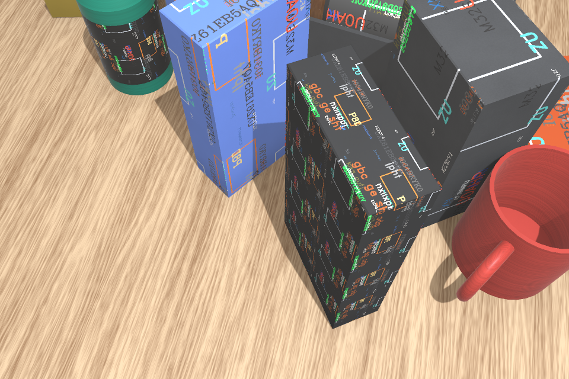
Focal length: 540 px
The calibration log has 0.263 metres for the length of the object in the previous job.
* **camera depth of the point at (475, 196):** 0.39 metres
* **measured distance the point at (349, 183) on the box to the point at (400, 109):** 0.172 metres
